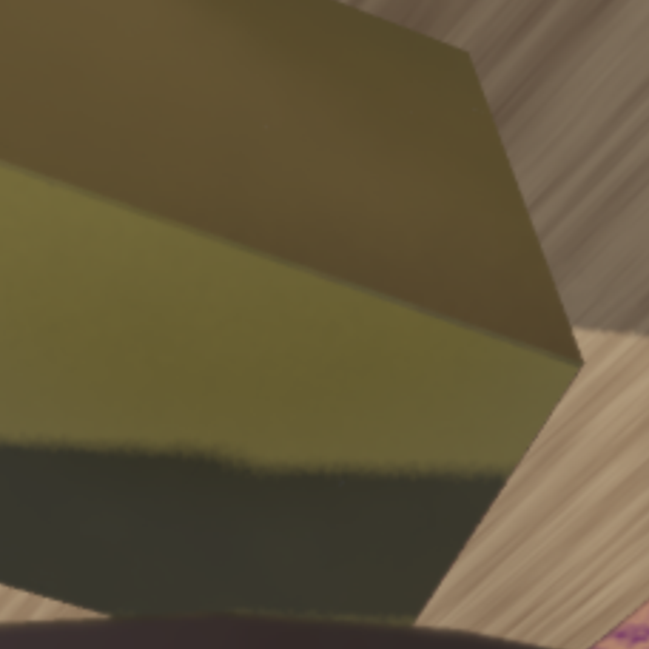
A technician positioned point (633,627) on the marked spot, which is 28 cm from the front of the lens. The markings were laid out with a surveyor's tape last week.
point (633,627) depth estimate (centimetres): 28
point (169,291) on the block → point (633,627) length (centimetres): 19
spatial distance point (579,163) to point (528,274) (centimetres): 7
